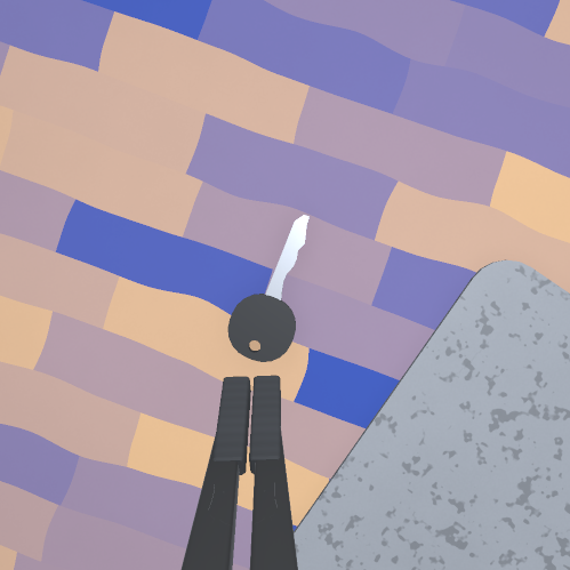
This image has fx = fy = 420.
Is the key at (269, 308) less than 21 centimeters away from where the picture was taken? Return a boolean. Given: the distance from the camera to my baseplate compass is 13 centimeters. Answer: True.
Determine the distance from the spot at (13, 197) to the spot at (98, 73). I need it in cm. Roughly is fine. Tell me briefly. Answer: 5 centimeters
